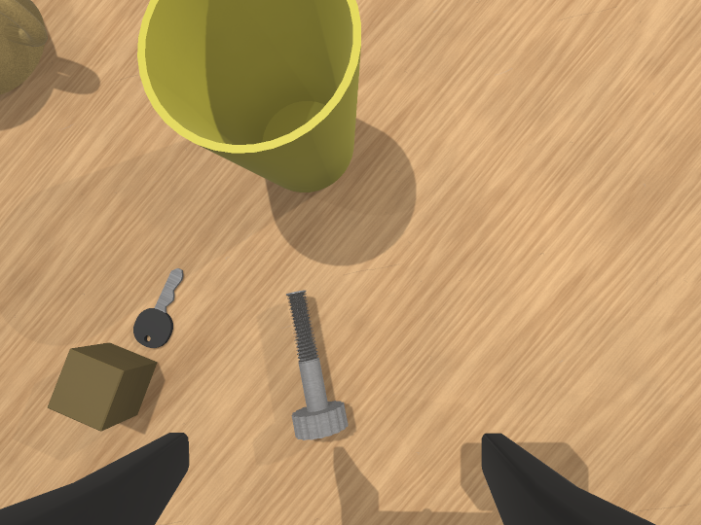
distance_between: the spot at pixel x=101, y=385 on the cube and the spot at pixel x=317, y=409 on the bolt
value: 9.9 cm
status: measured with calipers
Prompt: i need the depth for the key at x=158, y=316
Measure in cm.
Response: 22.2

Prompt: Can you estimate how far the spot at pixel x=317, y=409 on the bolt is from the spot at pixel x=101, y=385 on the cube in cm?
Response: 9.9

